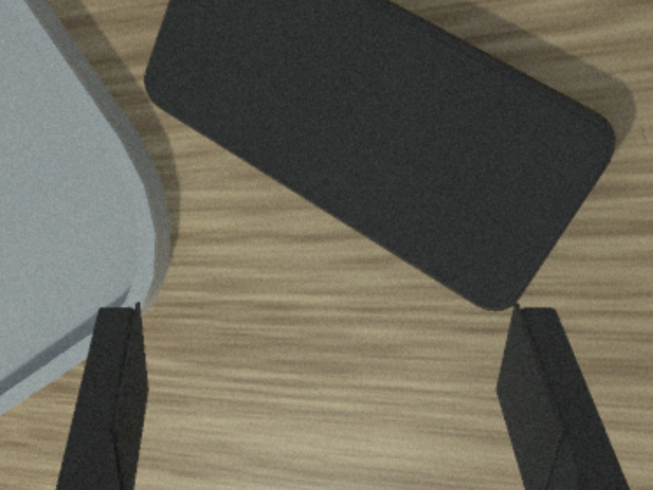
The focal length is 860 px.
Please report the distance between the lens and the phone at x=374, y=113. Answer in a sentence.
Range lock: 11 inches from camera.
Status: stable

The range from the camera to the phone at x=374, y=113 is 11 inches.

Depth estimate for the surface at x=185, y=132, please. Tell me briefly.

The depth of the surface at x=185, y=132 is 12.6 inches.

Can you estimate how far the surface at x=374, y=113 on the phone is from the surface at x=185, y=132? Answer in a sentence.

The direct distance between the surface at x=374, y=113 on the phone and the surface at x=185, y=132 works out to 3.2 inches.

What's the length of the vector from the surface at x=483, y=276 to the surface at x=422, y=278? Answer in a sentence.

Measured point to point, the surface at x=483, y=276 and the surface at x=422, y=278 are 1 inch apart.

